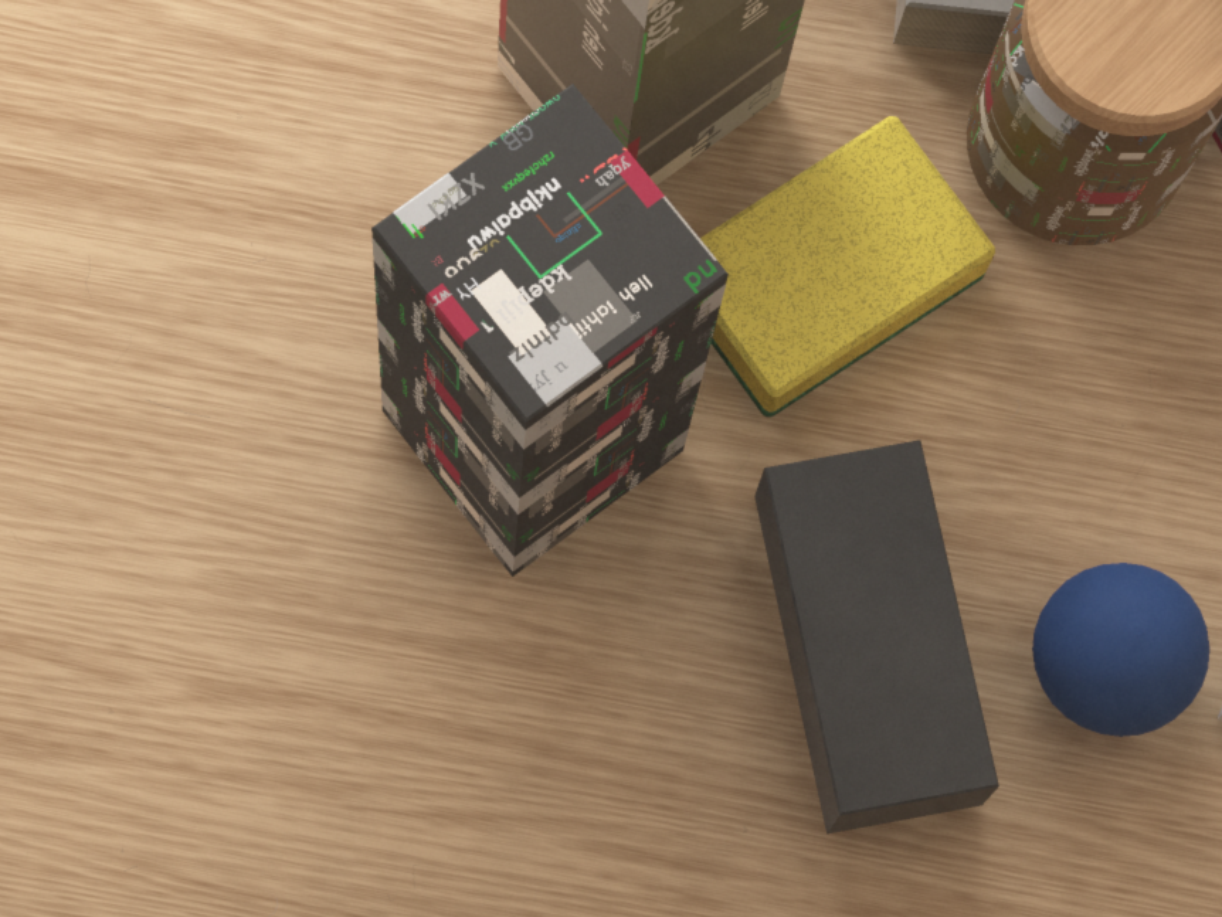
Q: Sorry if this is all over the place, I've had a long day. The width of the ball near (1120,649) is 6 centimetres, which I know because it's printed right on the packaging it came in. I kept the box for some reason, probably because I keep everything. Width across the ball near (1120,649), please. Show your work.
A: Actual span ≈ 6.0 cm (from the question)
So the width is 6.0 cm.
